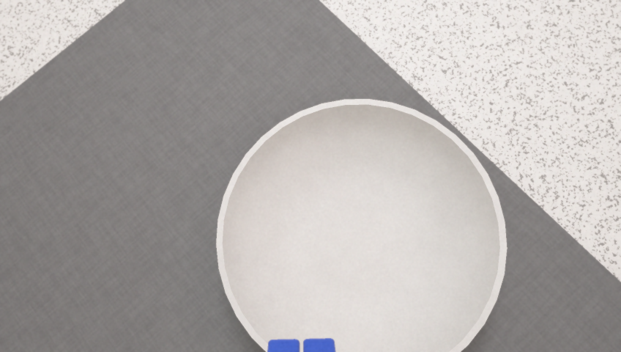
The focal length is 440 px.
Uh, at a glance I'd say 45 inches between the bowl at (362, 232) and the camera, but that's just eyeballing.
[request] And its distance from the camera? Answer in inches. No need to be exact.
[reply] approx. 10 inches
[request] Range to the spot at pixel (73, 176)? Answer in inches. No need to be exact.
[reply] approx. 11 inches
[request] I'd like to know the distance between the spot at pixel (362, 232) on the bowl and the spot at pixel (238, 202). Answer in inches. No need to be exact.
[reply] approx. 3 inches
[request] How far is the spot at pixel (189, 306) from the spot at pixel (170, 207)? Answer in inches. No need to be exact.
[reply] approx. 2 inches
